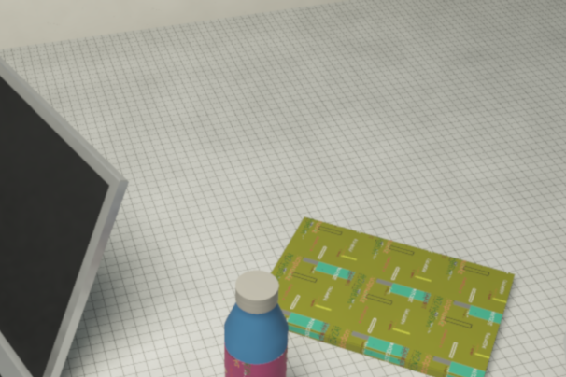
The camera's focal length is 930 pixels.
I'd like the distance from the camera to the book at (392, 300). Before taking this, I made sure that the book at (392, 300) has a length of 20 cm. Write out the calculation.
Actual size ≈ 20.0 cm (given)
Edge pixels: (276, 265), (497, 333)
Size in pixels = √((497 − 276)² + (333 − 265)²) = 231 px
Depth = focal length × actual size ÷ size in pixels = 930 × 20.0 ÷ 231 = 80.5 cm
